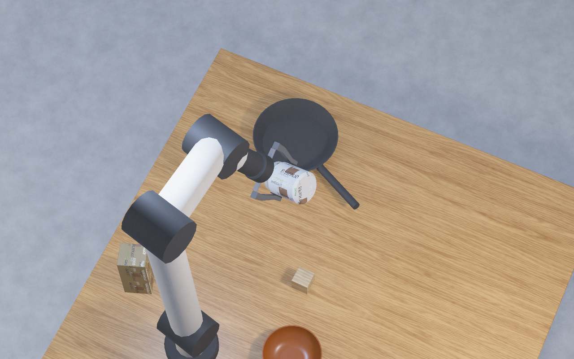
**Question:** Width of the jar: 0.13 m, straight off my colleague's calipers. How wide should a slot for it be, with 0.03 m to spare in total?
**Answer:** It works out to 0.16 m.

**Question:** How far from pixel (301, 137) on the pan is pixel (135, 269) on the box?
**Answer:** Straight line: 0.75 m.

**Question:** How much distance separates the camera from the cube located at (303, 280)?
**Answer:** Depth: 4.16 m.

